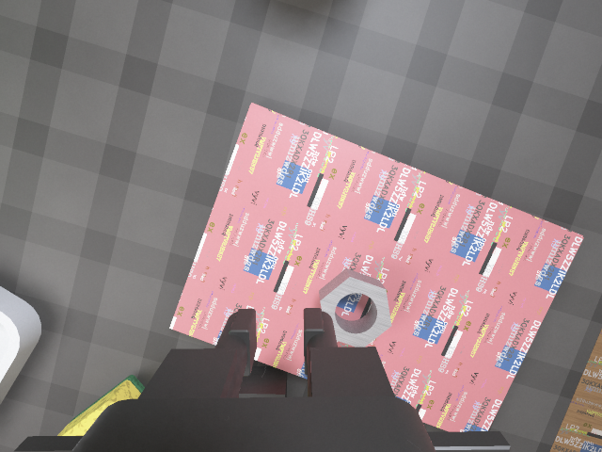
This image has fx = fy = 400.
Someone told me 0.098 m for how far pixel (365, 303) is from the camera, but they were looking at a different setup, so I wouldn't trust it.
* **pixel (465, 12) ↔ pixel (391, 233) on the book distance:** 0.139 m.
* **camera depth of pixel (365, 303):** 0.251 m.
